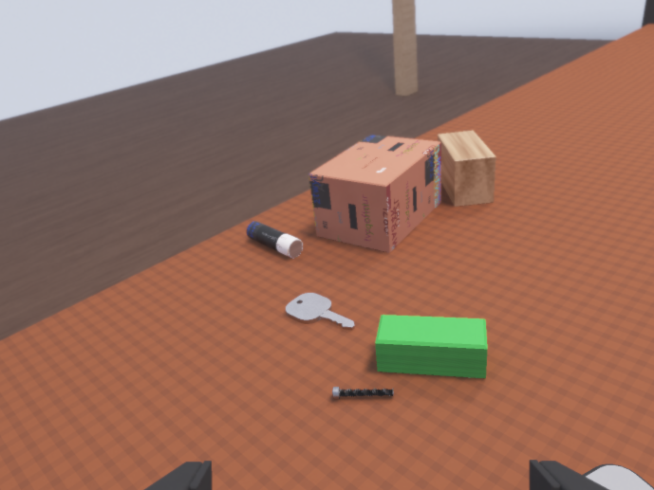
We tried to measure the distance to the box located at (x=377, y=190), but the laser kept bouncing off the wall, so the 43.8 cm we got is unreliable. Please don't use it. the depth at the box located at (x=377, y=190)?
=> The depth is 36.2 cm.
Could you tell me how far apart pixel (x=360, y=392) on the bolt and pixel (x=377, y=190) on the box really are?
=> They're about 14.8 cm apart.
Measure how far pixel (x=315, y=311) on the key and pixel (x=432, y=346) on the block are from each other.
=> It's about 8.6 cm.
